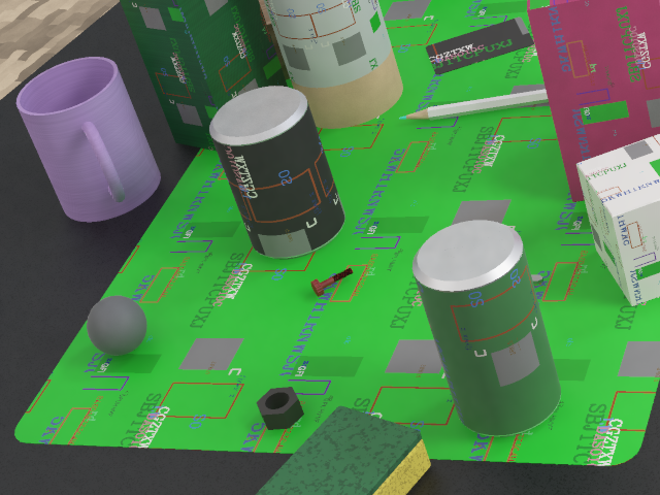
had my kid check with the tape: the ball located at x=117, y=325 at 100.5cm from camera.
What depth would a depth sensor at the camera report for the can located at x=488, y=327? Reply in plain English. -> The depth at the can located at x=488, y=327 is 82.8cm.
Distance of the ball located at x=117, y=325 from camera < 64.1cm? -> No.
